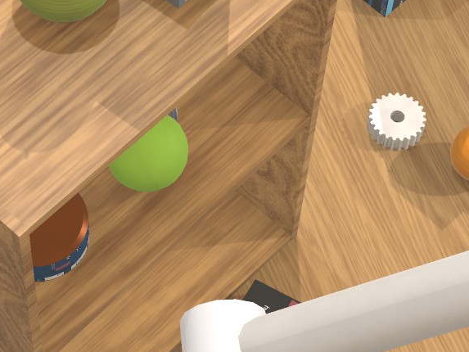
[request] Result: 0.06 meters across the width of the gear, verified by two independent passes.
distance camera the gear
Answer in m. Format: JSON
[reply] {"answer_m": 1.77}
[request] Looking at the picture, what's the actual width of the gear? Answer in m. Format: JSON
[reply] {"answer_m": 0.06}
